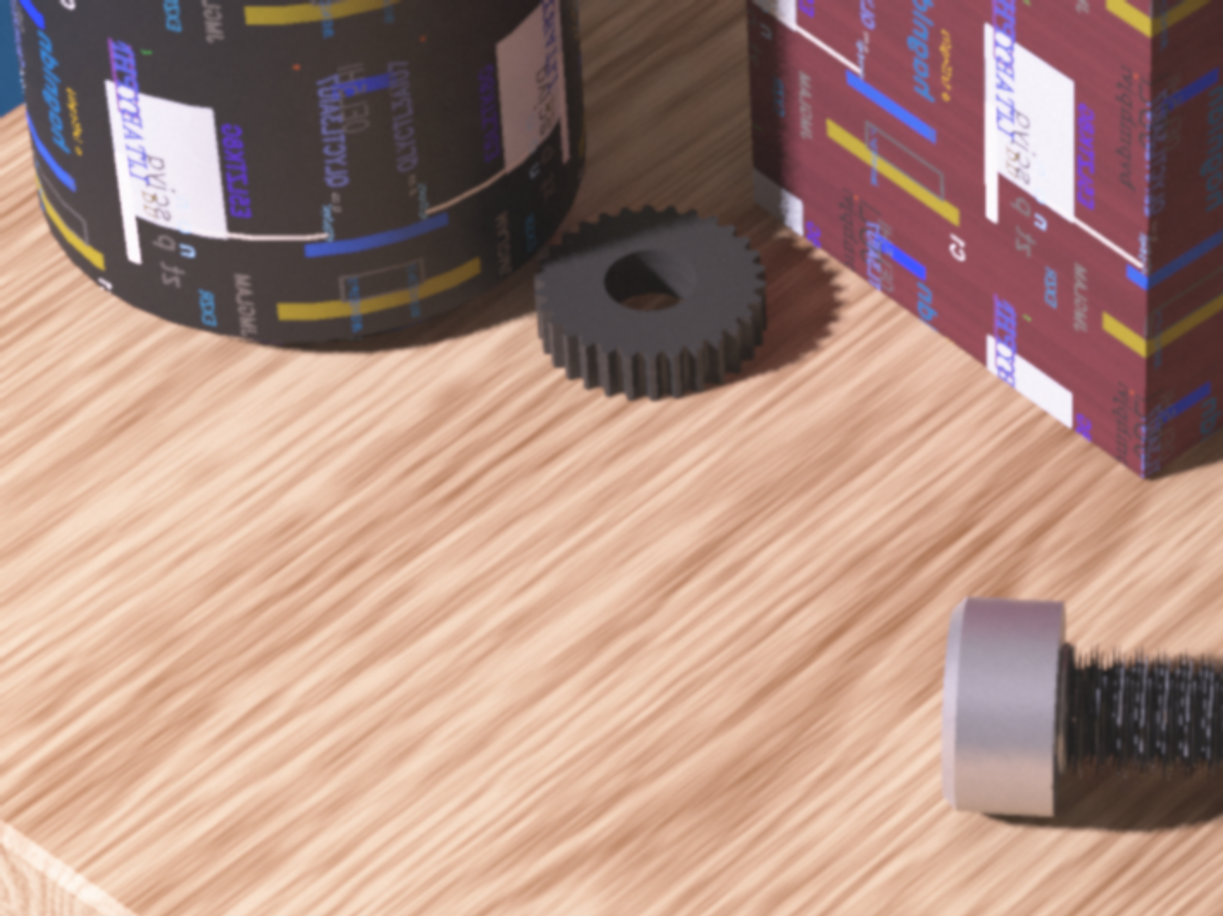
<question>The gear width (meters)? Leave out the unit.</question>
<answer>0.035</answer>
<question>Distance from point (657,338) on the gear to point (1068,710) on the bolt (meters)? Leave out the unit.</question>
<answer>0.111</answer>
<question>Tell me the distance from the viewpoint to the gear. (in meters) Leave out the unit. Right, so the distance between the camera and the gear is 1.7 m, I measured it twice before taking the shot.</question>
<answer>1.7</answer>
